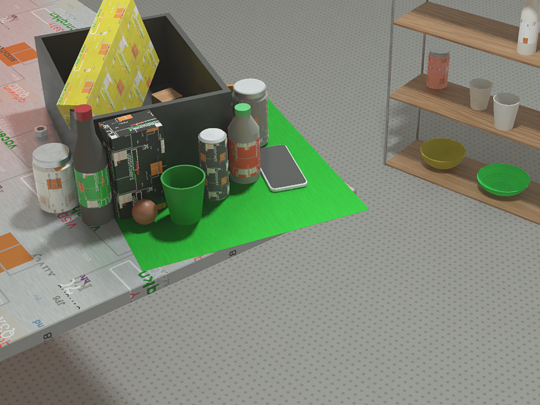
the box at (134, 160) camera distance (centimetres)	184
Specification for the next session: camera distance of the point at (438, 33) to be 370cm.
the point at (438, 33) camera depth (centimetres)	339
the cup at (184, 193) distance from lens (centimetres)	182
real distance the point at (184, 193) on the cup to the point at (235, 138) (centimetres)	18
